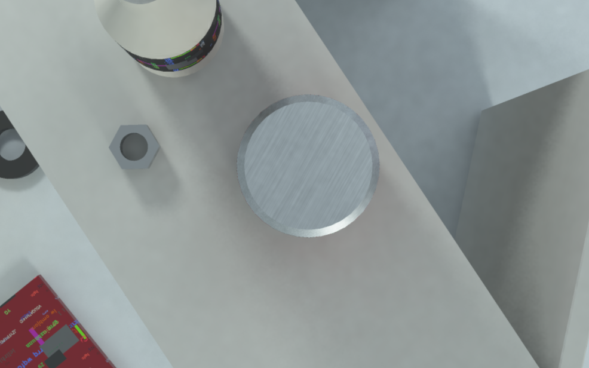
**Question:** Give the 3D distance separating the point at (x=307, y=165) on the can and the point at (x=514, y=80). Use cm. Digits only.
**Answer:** 72.1

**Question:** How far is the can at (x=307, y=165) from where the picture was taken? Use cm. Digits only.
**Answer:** 72.7

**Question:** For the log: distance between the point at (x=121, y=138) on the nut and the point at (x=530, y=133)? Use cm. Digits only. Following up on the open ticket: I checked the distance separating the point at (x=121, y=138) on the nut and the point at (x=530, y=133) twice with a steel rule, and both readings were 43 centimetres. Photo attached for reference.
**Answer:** 43

